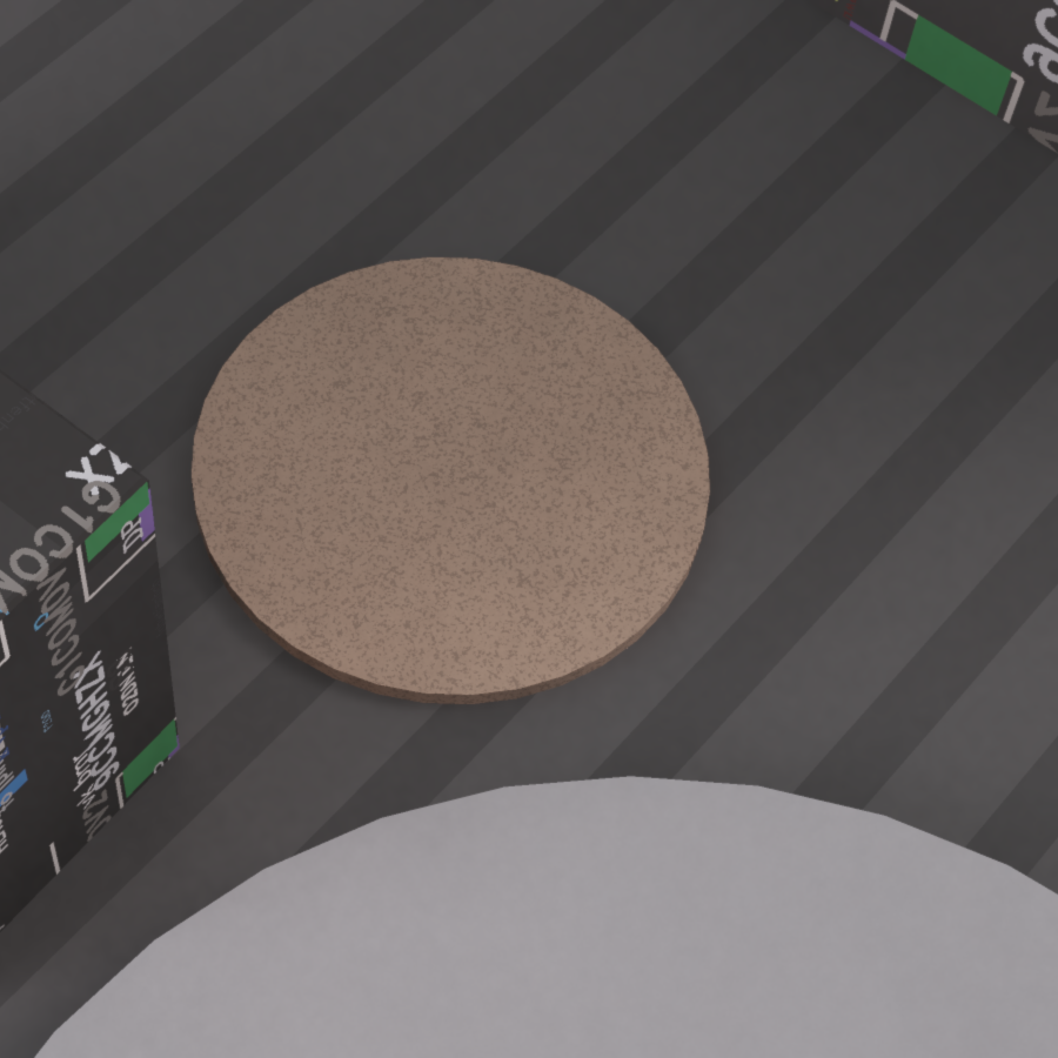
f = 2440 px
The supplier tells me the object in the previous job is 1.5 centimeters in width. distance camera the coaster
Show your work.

Real size ≈ 10.3 cm
Opposite edges: (192, 480), (708, 480)
Size in the image = 708 - 192 = 516 px
Depth = focal length * real size / size in the image = 2440 * 10.3 / 516 = 48.7 cm
